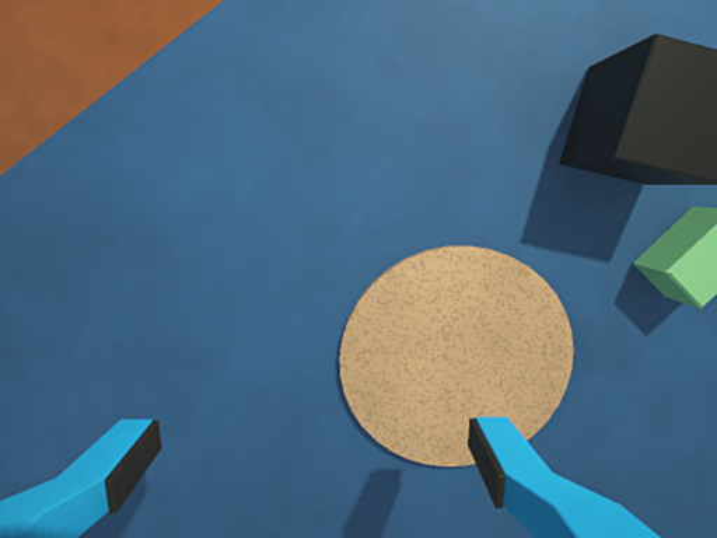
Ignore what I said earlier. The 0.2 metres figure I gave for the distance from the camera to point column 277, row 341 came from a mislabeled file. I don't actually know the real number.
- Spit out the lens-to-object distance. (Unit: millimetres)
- about 173 mm
